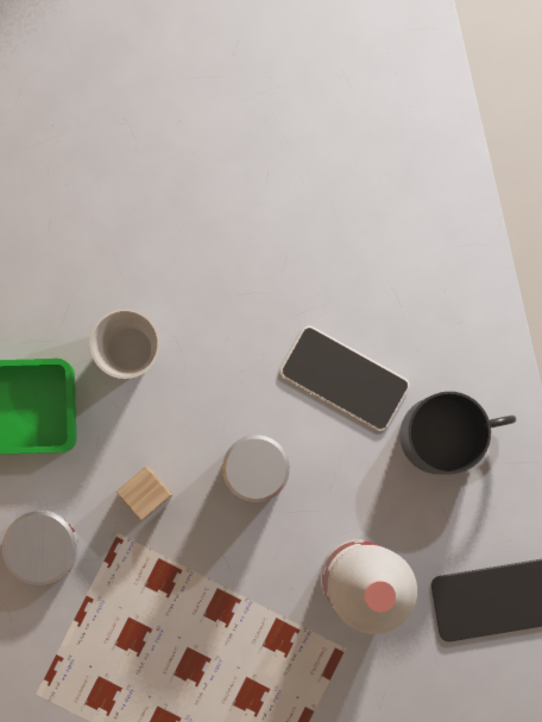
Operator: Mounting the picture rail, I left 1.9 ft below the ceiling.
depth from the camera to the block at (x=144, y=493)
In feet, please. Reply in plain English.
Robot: It's 6 ft away.
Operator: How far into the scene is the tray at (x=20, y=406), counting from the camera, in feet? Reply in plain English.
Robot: About 6.1 ft from the camera.
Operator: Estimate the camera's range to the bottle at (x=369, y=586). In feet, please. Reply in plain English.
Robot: Its depth is about 5.1 ft.
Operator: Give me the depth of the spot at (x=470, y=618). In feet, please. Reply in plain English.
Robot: Depth: 6.1 ft.
